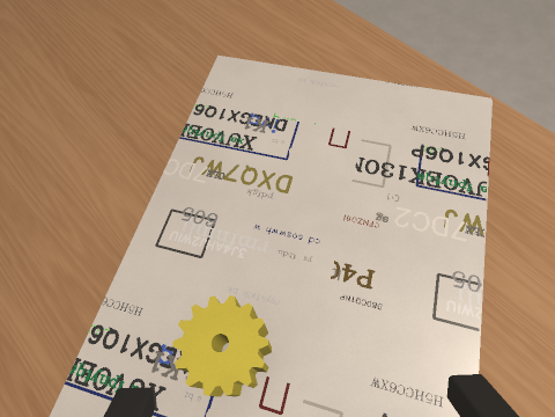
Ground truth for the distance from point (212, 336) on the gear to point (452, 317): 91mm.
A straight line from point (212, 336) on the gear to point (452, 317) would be 91mm long.
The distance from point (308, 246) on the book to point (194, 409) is 76mm.
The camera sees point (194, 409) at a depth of 139mm.
